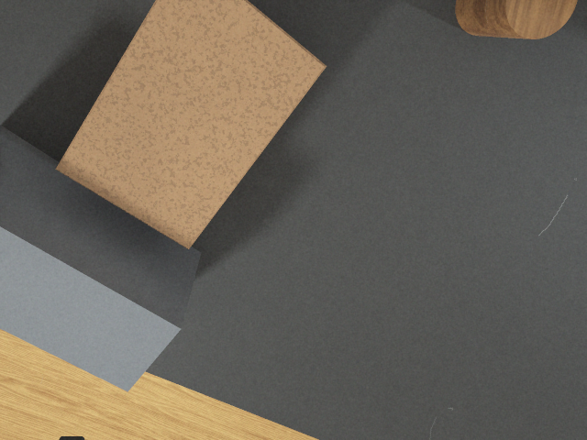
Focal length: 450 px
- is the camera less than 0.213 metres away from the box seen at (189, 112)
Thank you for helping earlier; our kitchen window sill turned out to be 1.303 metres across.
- yes
